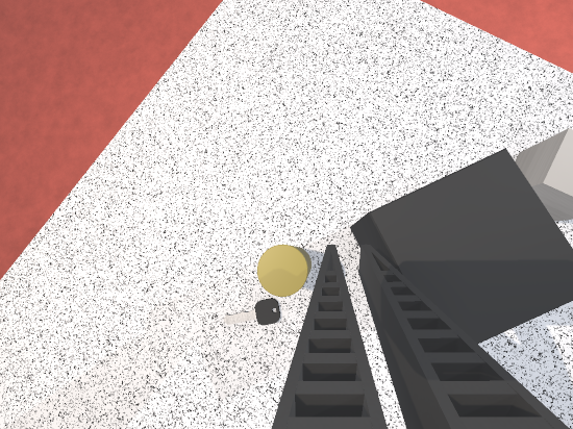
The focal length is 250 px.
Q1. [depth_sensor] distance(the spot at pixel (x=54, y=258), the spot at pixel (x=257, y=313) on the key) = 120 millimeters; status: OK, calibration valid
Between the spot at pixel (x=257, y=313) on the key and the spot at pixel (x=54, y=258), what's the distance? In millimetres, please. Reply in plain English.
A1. It's 120 millimeters.

